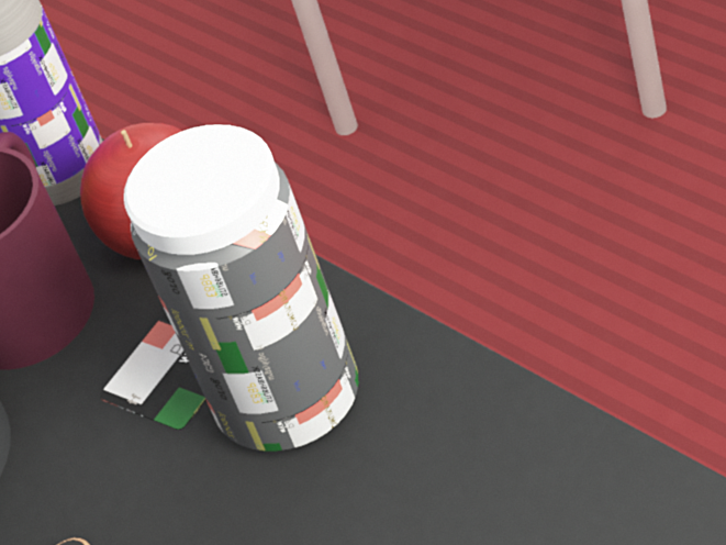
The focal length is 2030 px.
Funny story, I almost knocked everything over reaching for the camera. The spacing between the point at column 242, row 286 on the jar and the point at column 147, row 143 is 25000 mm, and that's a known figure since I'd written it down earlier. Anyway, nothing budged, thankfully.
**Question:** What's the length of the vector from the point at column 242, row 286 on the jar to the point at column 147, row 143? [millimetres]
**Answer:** About 182 mm, going by the photo. Is 25000 mm a typo?

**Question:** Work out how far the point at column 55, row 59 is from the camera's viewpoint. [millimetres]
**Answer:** ~1060 mm

